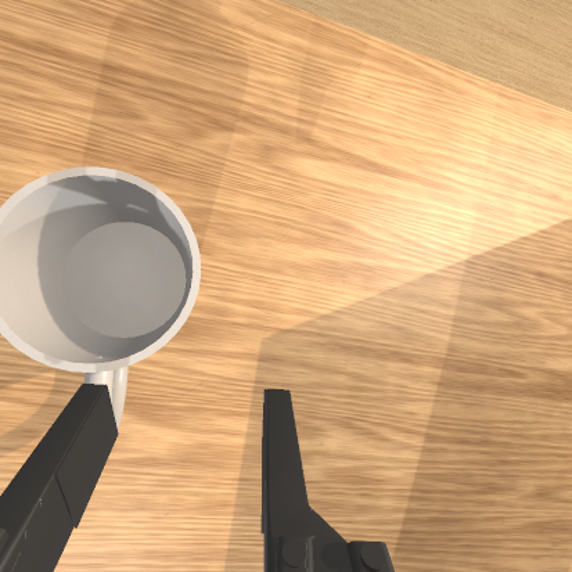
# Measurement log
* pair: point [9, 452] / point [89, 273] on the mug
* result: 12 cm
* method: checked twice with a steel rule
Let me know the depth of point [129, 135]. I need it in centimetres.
23.2 centimeters
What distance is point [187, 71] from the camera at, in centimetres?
24.6 centimeters
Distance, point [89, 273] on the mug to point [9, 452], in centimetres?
12 centimeters
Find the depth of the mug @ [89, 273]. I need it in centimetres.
21.7 centimeters
